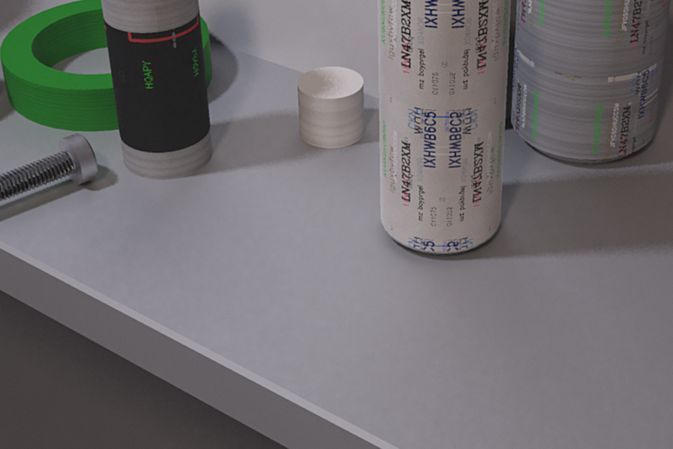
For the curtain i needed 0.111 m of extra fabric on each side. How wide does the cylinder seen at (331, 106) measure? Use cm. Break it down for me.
Depth ≈ 60.5 cm
Edges: (298, 108), (363, 106)
Apparent size = √((363 - 298)² + (108 - 106)²) = 65 px
Focal length ≈ 1240 px
Real size = depth × apparent size / focal length = 60.5 × 65 / 1240 = 3.2 cm
